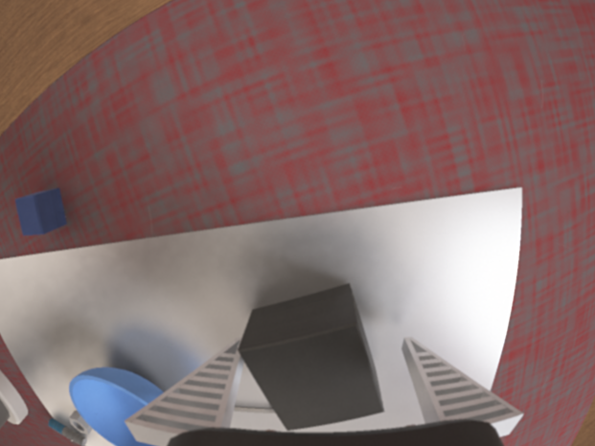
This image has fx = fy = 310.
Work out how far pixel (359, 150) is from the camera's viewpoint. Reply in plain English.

111 mm or so.

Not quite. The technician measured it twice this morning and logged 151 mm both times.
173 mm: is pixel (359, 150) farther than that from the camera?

No.

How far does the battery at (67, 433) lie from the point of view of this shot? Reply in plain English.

The camera is 250 mm from the battery at (67, 433).

